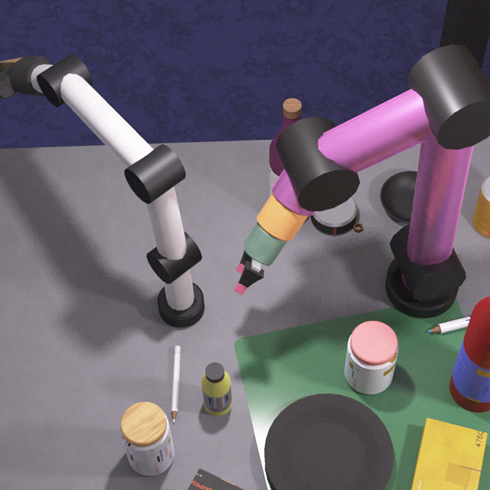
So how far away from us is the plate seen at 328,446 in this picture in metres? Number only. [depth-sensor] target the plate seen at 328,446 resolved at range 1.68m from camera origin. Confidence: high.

1.68

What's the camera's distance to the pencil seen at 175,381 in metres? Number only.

1.74

